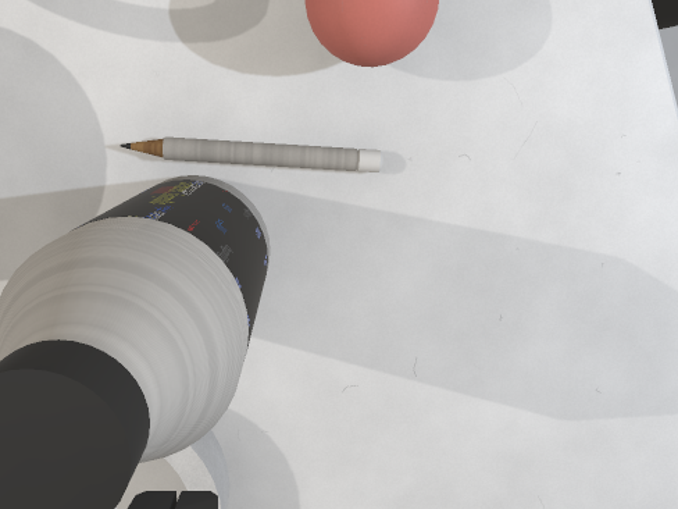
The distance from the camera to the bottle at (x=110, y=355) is 119 millimeters.
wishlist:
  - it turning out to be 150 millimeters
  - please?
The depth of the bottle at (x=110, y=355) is 119 millimeters.
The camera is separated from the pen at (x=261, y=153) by 239 millimeters.
